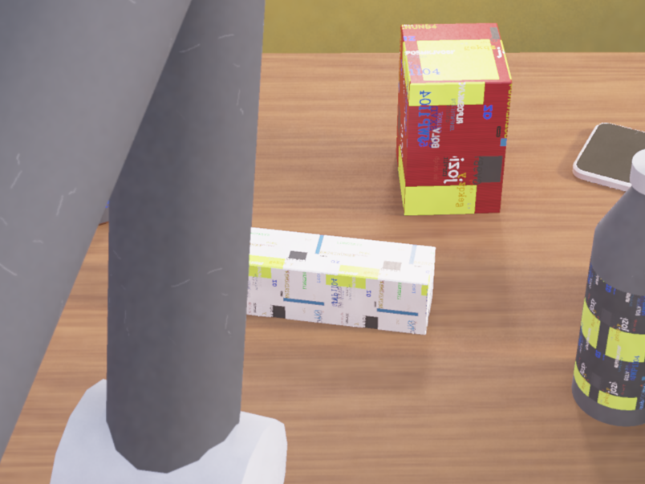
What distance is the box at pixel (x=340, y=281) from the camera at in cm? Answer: 97.8 cm.
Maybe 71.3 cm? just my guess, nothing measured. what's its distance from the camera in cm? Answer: 97.8 cm.
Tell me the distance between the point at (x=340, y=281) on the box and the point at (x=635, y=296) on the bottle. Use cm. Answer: 20.9 cm.
